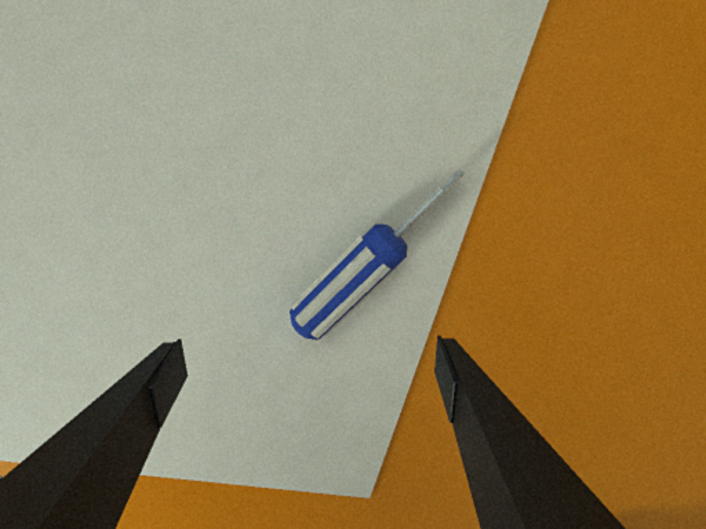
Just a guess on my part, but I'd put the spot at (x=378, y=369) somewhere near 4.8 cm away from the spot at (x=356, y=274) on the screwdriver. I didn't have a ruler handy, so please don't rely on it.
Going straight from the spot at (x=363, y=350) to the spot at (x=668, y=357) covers 15.9 cm.
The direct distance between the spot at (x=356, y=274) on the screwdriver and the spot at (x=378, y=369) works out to 6.6 cm.
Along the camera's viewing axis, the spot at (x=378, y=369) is 22 cm out.
